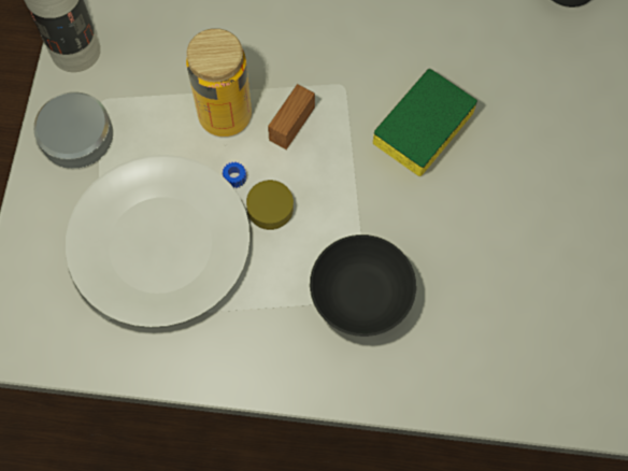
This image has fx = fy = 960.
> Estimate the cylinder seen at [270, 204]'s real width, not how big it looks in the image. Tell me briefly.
For the cylinder seen at [270, 204], the width is 2 inches.
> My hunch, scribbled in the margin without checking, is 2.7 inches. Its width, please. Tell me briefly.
In reality, the cylinder seen at [270, 204] is 2 inches wide.
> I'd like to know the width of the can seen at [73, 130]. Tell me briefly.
The true width of the can seen at [73, 130] is 3.2 inches.
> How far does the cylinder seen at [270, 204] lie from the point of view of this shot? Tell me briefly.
The cylinder seen at [270, 204] sits 41.8 inches from the camera.
